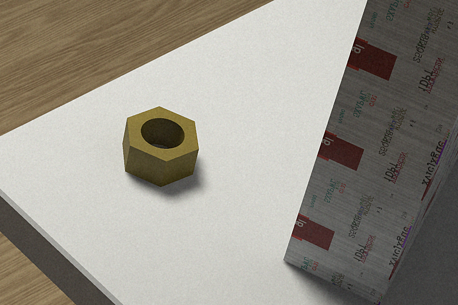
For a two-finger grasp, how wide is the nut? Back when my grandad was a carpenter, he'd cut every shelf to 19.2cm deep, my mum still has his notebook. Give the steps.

Depth ≈ 76.6 cm
Endpoints: (123, 138), (196, 155)
Span in pixels = √((196 − 123)² + (155 − 138)²) = 75 px
Focal length ≈ 1390 px
True span = depth × span in pixels / focal length = 76.6 × 75 / 1390 = 4.1 cm
